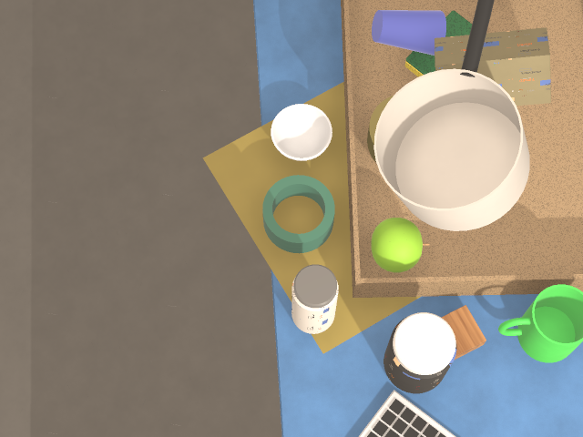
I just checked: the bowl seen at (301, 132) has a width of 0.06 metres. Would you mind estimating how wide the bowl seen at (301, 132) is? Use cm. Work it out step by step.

Physical size = 6.0 cm (from the question)
No estimate is needed, so the answer is 6.0 cm.
